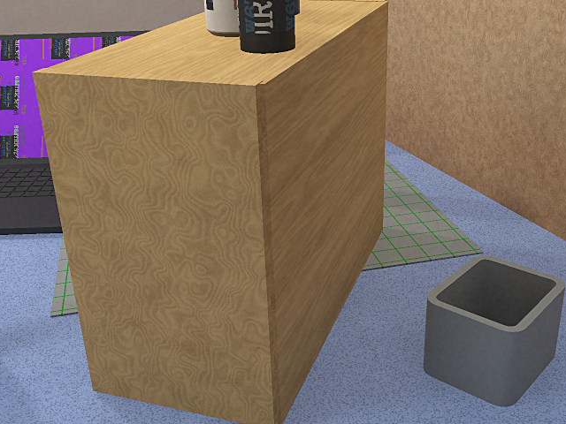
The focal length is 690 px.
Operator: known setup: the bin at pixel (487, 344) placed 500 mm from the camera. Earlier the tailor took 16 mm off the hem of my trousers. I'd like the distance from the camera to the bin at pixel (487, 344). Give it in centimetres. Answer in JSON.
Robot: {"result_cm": 50}
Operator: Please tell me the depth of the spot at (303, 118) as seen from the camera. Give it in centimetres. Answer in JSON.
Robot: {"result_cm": 47.2}
